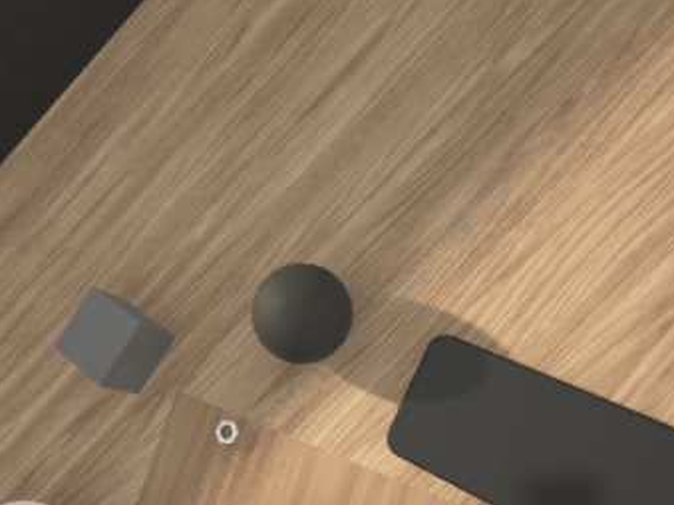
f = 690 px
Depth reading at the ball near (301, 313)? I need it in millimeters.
358 millimetres
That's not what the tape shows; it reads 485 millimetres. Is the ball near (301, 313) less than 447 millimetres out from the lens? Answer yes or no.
No
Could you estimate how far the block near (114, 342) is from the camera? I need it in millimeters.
534 millimetres
